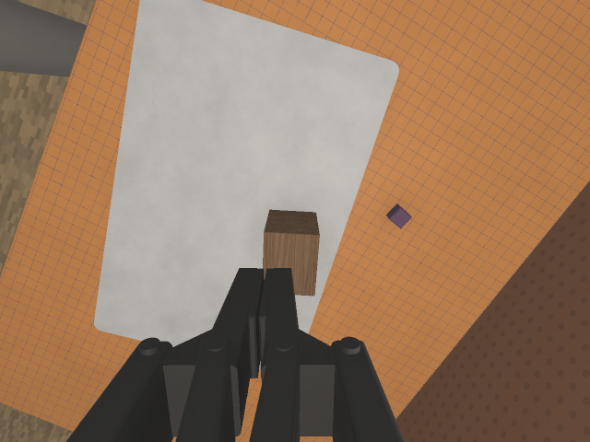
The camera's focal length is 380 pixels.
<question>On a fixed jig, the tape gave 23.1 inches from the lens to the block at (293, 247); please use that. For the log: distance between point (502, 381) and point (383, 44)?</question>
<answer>35.7 inches</answer>
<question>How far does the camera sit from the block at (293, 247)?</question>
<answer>23.1 inches</answer>
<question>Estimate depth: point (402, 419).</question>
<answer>50.9 inches</answer>
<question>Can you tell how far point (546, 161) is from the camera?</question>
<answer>26.4 inches</answer>
